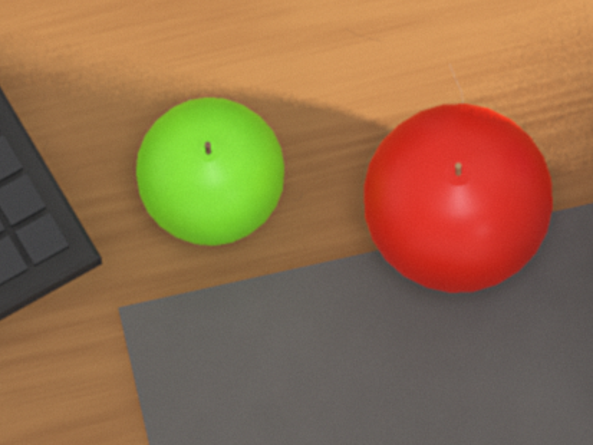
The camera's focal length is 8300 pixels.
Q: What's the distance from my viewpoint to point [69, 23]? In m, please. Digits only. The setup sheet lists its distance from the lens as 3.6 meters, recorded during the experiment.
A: 3.6
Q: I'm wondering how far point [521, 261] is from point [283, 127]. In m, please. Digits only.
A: 0.13
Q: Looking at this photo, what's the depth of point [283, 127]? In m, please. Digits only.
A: 3.59
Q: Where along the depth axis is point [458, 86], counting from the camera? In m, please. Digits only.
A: 3.59
